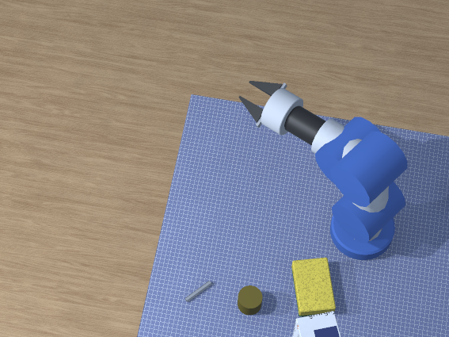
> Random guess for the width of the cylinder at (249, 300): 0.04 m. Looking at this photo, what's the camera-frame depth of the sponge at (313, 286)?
2.4 m
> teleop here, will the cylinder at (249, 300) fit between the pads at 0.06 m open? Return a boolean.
true
